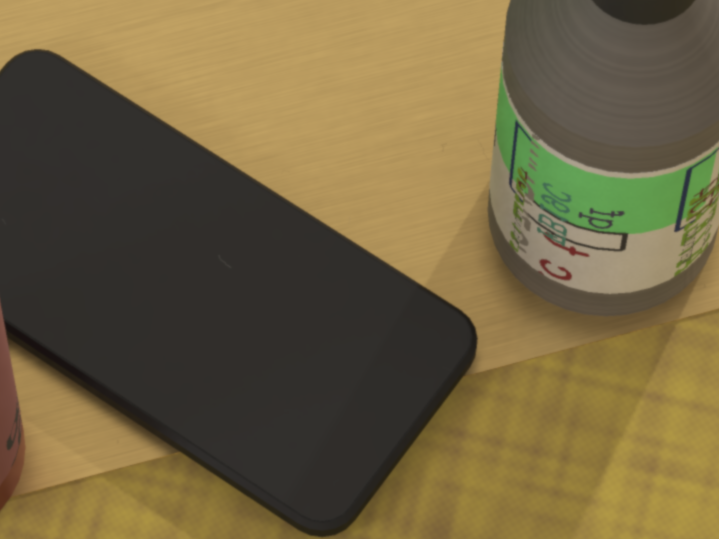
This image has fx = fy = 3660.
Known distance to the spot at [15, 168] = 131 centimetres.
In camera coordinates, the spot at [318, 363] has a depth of 127.9 centimetres.
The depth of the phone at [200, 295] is 129 centimetres.
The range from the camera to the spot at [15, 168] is 131 centimetres.
